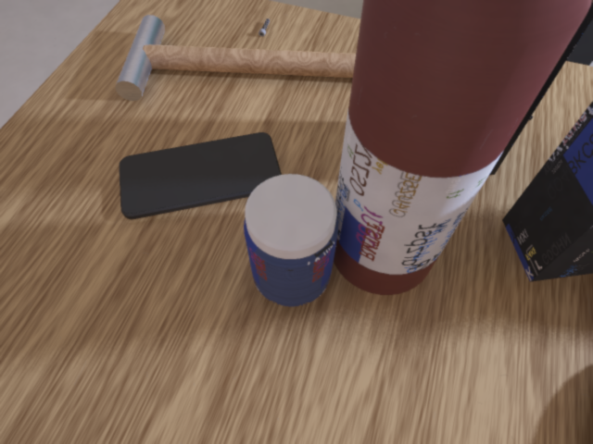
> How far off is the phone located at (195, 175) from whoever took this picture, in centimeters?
~40.6 centimeters
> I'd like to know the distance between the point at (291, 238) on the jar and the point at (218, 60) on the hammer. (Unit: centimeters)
~28.2 centimeters
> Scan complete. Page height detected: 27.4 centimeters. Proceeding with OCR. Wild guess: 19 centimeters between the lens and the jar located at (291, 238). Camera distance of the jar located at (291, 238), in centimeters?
~27.1 centimeters
